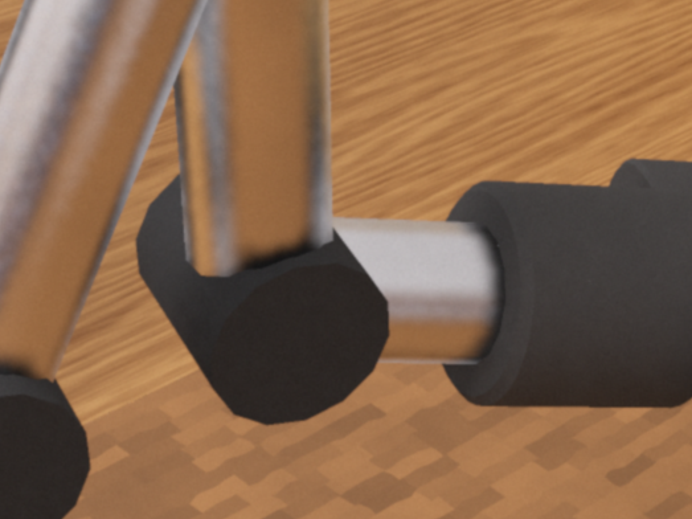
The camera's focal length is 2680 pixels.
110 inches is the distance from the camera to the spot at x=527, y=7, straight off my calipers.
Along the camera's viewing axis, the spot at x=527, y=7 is 110 inches out.
